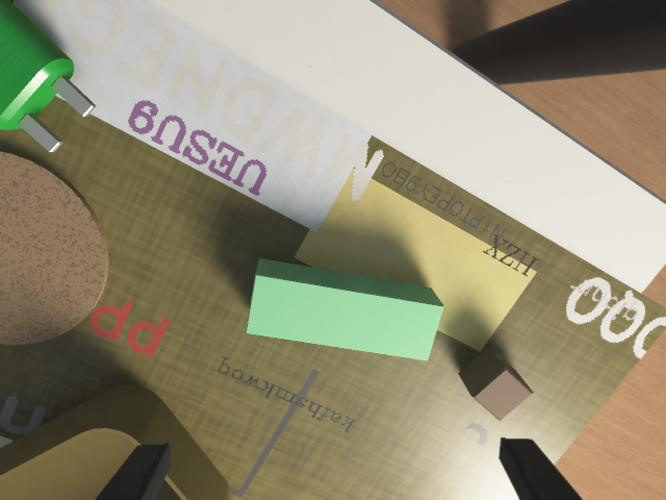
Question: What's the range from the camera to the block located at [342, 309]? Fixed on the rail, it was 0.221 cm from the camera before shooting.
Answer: About 0.221 metres, going by the photo. Is 0.221 cm a typo?

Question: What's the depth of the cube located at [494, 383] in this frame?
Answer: 0.239 metres

